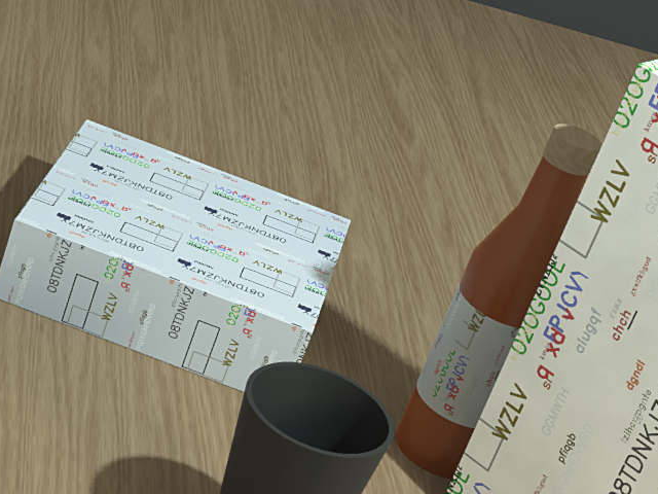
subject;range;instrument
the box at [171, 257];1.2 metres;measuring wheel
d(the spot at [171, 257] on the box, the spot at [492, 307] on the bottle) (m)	0.202
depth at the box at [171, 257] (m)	1.2
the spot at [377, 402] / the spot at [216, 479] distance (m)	0.138
